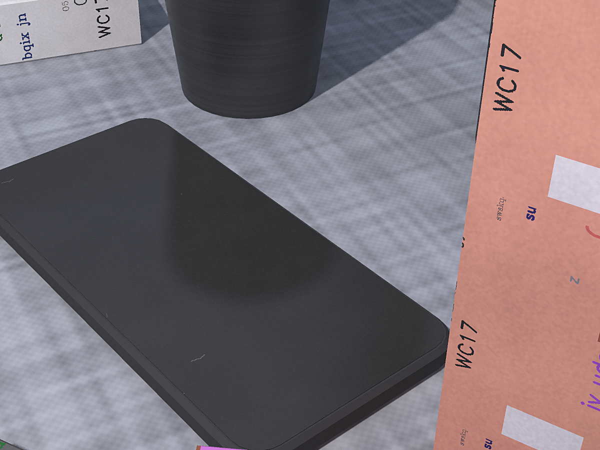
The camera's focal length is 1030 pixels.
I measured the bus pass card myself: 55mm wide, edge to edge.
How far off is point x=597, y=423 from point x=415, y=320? 116mm
